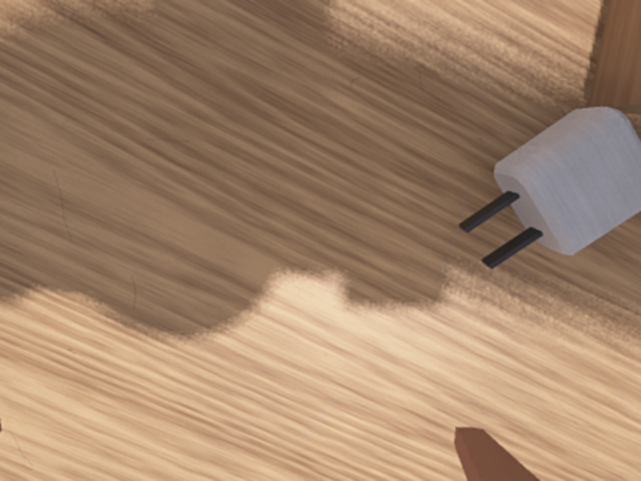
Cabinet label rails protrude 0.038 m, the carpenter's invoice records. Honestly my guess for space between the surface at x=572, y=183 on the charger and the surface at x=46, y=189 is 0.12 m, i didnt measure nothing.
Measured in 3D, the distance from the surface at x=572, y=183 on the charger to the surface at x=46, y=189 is 0.144 m.
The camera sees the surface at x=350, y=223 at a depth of 0.137 m.
